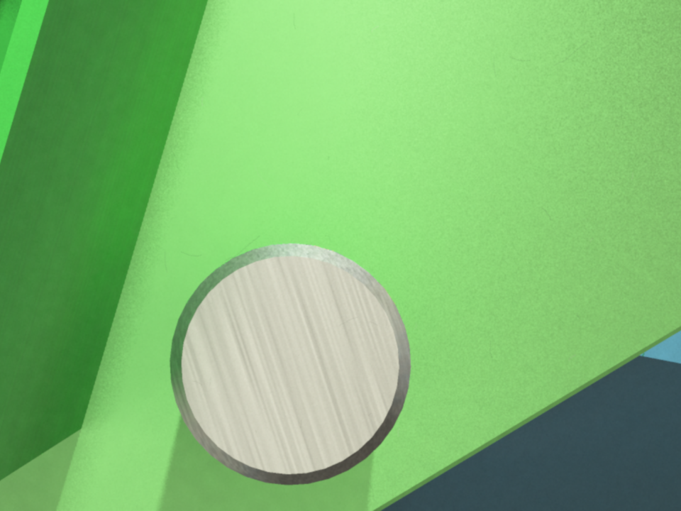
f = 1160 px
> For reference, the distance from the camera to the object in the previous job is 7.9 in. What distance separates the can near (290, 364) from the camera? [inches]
Roughly 13.8 in.
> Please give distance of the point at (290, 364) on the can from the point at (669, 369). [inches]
Approximately 35.2 in.
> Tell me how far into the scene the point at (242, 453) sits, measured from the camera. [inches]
Roughly 13.8 in from the viewpoint.
